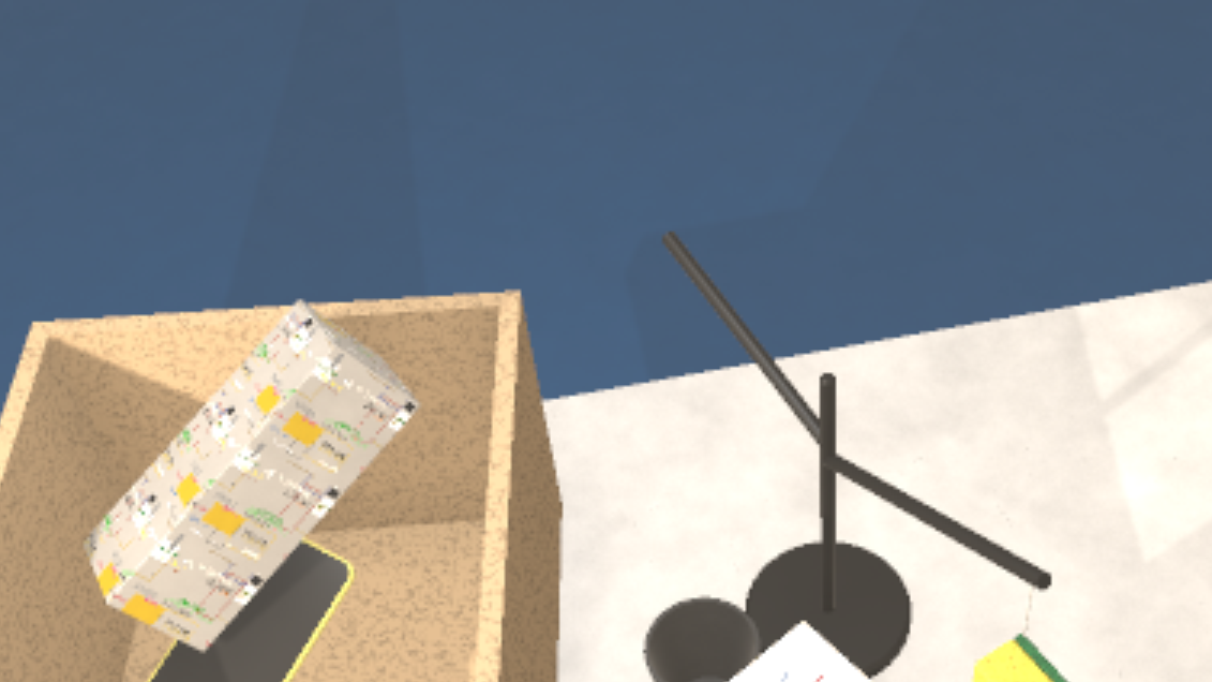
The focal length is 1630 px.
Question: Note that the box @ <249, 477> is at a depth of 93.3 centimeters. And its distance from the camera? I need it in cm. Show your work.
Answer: Distance from the camera = 93.3 cm (given)
No estimate is needed, so the answer is 93.3 cm.
